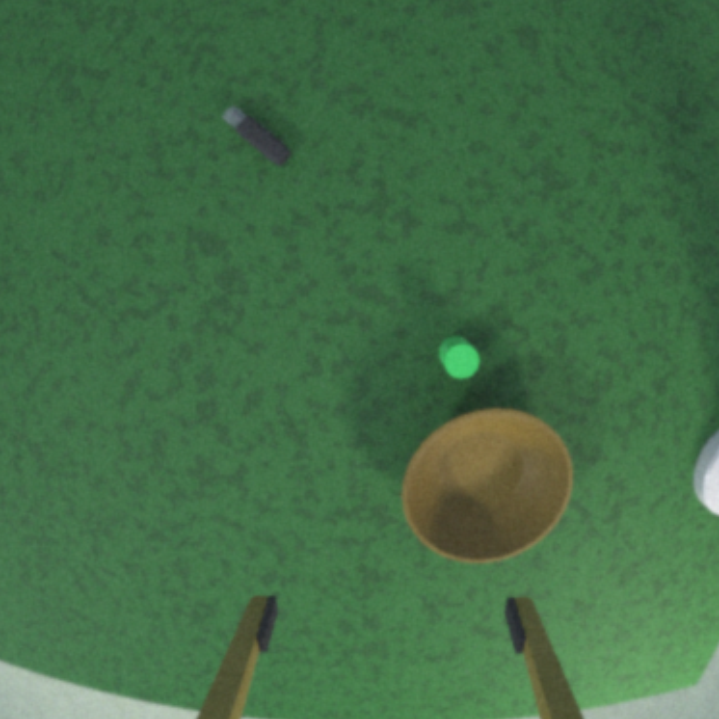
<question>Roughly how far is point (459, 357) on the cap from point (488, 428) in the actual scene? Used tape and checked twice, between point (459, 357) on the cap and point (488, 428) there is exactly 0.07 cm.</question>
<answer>Roughly 0.07 m. The 0.07 cm figure must have the wrong number or unit.</answer>
